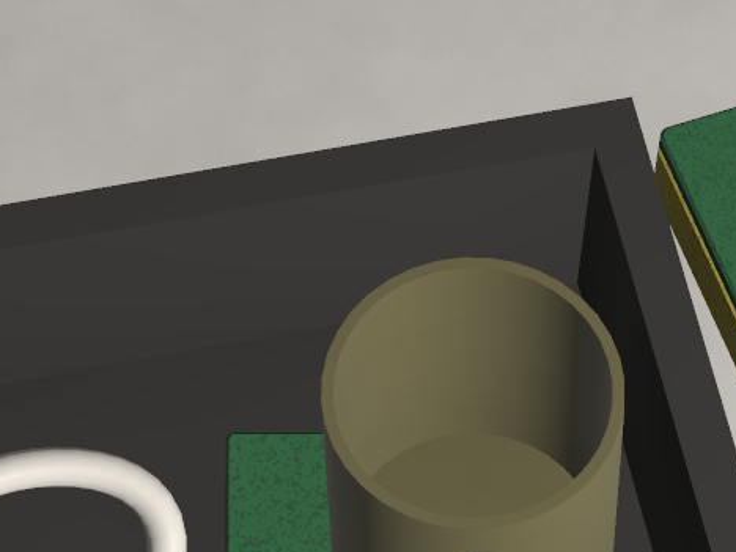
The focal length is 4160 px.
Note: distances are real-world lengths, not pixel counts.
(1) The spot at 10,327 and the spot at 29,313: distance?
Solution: 8 millimetres
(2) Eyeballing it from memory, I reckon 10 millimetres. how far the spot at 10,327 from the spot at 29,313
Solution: 8 millimetres
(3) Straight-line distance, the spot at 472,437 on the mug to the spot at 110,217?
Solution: 114 millimetres
